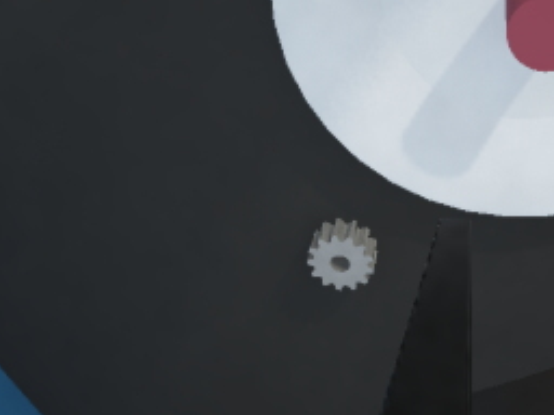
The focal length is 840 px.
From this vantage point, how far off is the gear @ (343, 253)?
19.9in
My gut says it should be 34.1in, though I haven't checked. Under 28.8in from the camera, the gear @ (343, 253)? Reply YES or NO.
YES
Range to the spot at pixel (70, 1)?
18.8in
